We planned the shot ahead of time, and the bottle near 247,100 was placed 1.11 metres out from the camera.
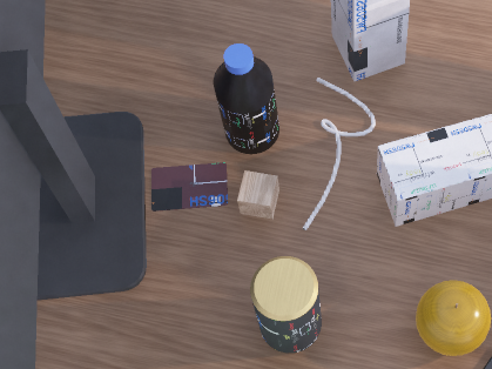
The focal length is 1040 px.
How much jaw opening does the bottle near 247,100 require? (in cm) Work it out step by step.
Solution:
Distance ≈ 111.0 cm (as stated)
Opposite edges: (219, 103), (274, 94)
Apparent size = √((274 - 219)² + (103 - 94)²) = 56 px
Physical size = distance × apparent size / focal length = 111.0 × 56 / 1040 = 6.0 cm
